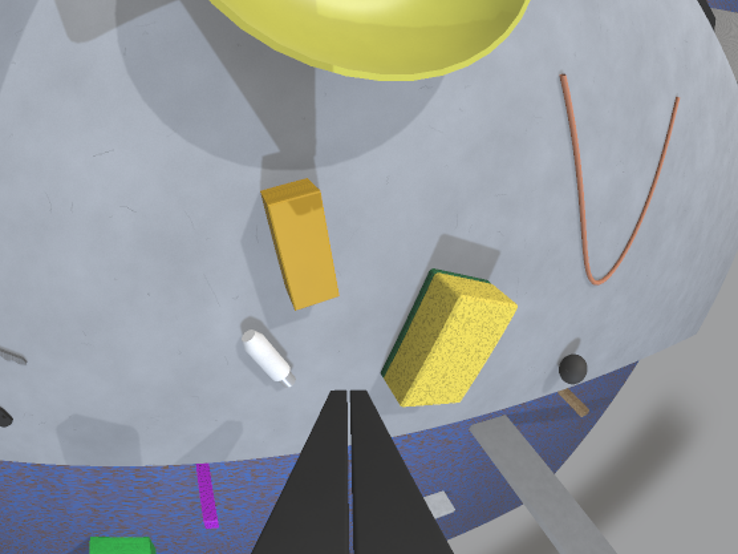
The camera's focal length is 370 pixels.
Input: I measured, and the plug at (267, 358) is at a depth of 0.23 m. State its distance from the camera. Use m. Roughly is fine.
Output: The depth is 0.23 m.
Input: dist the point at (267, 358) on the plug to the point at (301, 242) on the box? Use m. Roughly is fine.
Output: Straight line: 0.09 m.
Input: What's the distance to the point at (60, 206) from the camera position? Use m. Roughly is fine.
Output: It's 0.15 m away.
